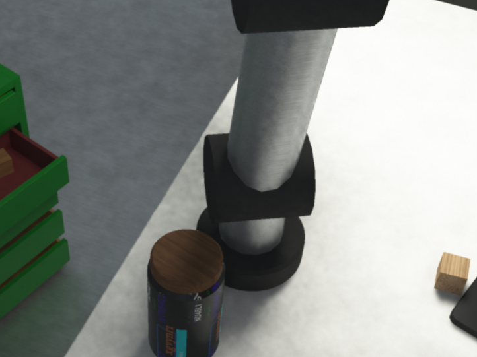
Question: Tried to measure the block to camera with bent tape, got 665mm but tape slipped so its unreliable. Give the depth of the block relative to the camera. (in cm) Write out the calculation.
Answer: Actual size ≈ 3.3 cm
Edges: (437, 269), (468, 277)
Size in pixels = √((468 - 437)² + (277 - 269)²) = 32 px
Focal length ≈ 860 px
Distance from the camera = focal length × actual size / size in pixels = 860 × 3.3 / 32 = 88.7 cm
